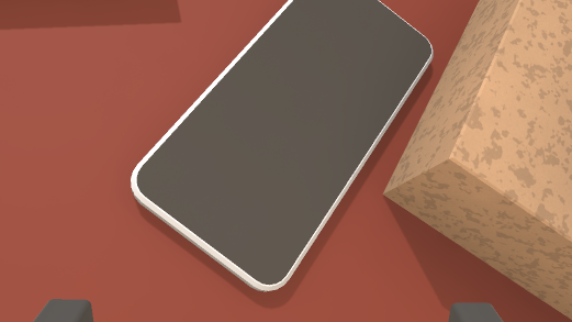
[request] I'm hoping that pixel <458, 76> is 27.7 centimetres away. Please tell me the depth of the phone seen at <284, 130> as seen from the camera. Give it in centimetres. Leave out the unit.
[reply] 19.2
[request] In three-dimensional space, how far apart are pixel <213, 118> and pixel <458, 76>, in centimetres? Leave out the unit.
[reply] 10.9
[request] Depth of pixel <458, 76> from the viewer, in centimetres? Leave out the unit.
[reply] 20.6
